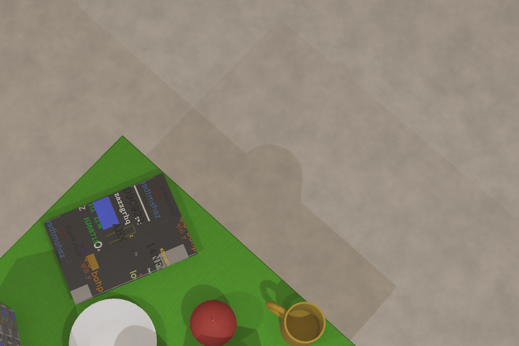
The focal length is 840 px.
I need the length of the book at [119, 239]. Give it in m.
Around 0.22 metres

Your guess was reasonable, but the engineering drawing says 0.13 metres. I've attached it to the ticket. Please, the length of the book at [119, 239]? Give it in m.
0.13 metres

